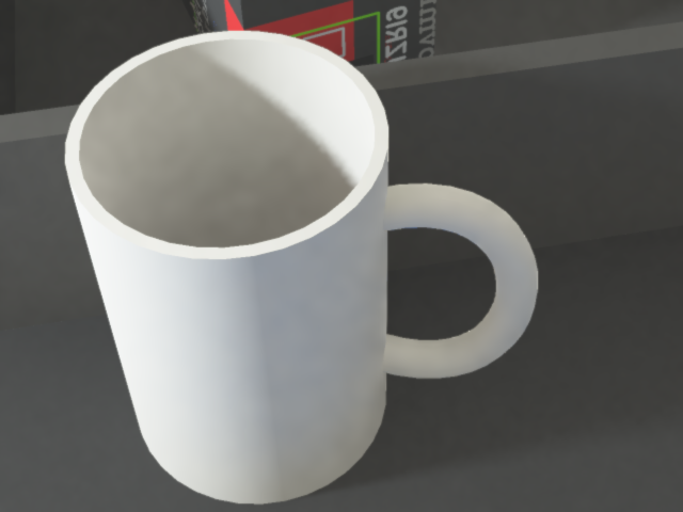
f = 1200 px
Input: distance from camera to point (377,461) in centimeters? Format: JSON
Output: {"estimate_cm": 32.6}
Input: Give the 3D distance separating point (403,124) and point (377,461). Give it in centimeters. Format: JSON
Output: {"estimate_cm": 9.2}
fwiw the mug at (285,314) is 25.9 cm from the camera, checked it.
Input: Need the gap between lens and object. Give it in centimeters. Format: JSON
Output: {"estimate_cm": 25.9}
